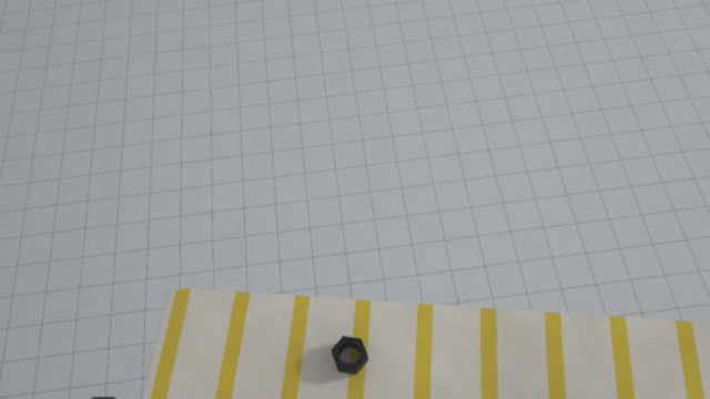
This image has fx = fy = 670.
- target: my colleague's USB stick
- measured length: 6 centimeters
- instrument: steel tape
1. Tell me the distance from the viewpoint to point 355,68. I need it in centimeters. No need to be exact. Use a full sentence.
Point 355,68 sits 43 centimeters from the camera.
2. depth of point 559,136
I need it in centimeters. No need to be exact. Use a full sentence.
The range from the camera to point 559,136 is 39 centimeters.
